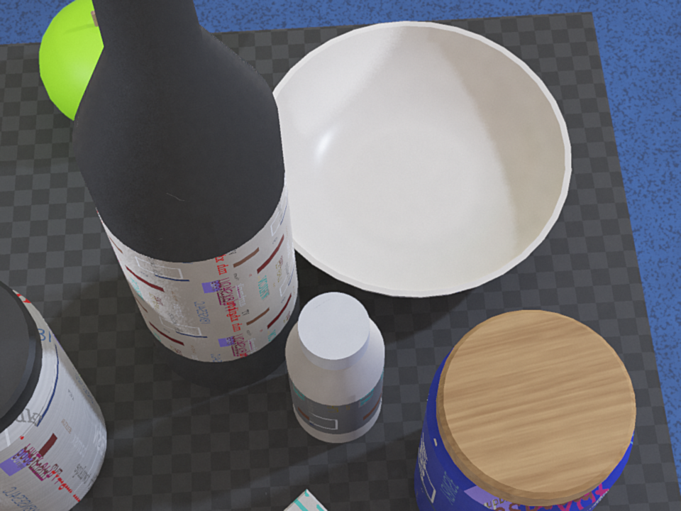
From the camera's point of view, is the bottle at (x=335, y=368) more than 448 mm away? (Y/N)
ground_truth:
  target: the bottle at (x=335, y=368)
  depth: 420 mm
N
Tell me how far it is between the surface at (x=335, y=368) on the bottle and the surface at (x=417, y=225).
It comes to 122 mm.
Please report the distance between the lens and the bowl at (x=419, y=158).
Depth: 538 mm.
